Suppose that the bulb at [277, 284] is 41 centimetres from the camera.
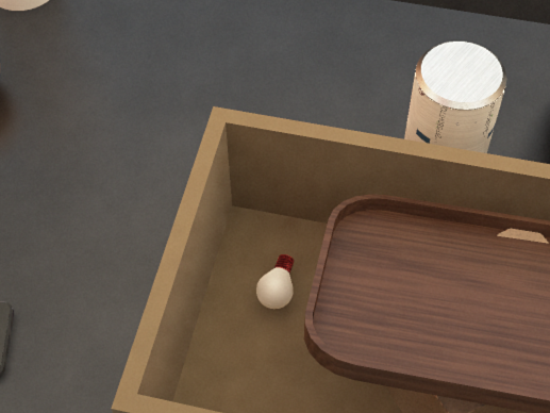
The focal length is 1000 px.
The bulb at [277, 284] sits 41 centimetres from the camera.
